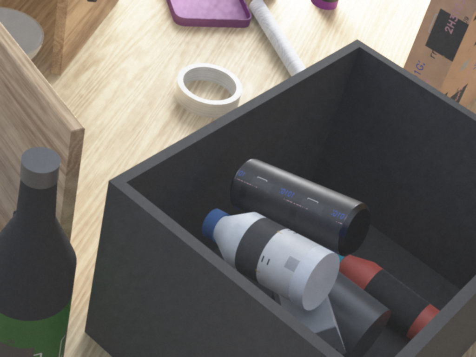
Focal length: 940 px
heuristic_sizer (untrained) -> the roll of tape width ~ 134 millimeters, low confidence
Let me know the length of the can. 140 millimeters.
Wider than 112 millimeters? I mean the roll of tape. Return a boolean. False
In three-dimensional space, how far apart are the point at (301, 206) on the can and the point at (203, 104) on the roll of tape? 436 millimeters.
